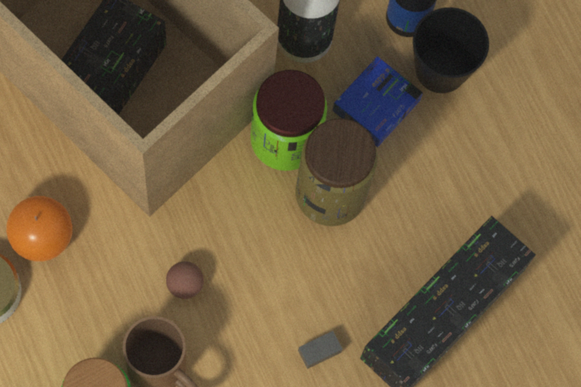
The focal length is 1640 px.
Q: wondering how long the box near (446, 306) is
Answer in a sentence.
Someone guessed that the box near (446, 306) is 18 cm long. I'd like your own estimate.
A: It's 22 cm long.
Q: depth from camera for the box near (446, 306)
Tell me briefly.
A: 179 cm.
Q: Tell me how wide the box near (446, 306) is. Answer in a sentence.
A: I'd estimate 7 cm.
